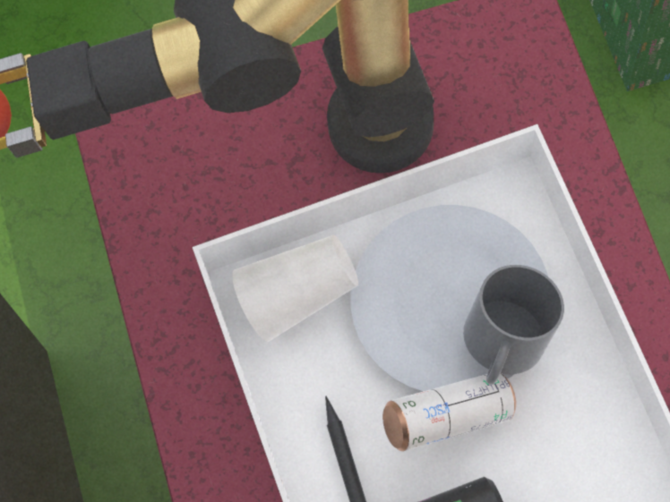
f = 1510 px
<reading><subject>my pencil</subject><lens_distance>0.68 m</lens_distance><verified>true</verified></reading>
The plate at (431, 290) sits 1.67 m from the camera.
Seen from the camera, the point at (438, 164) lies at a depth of 1.65 m.
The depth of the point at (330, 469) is 1.61 m.
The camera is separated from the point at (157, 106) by 1.78 m.
